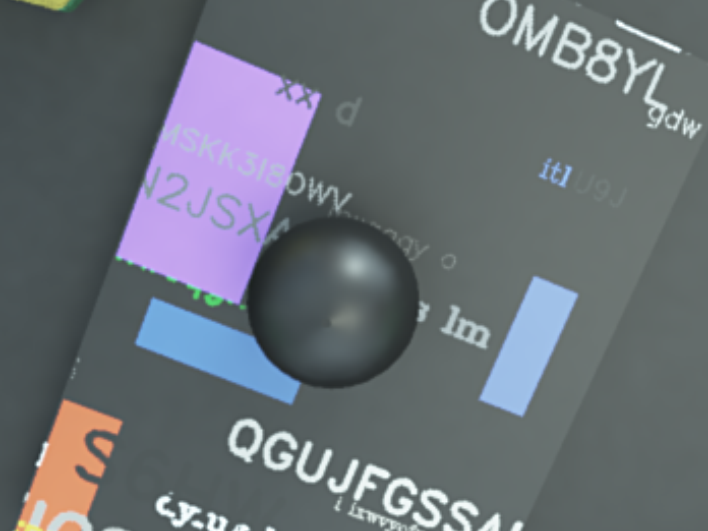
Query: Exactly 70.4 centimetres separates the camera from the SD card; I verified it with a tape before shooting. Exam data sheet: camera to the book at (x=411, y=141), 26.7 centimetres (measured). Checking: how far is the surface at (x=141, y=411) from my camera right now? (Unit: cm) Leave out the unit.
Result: 28.8
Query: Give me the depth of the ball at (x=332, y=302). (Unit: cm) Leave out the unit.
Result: 22.8
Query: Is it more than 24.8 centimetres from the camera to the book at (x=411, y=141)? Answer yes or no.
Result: yes
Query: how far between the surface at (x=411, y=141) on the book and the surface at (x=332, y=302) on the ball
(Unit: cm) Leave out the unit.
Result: 6.6
